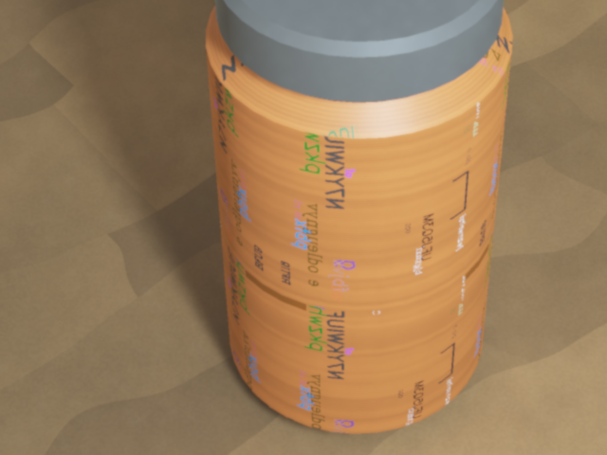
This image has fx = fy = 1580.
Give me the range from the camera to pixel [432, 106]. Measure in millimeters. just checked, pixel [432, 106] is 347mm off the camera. Pixel [432, 106] is at a depth of 347mm.
